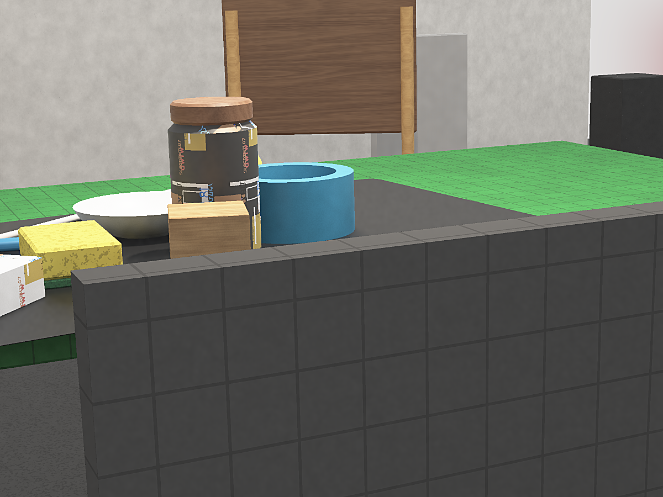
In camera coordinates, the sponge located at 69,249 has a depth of 76.2 cm.
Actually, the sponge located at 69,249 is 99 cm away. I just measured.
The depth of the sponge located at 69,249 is 99 cm.
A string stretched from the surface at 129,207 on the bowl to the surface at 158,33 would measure 437.6 cm.
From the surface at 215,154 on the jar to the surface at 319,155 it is 526.3 cm.
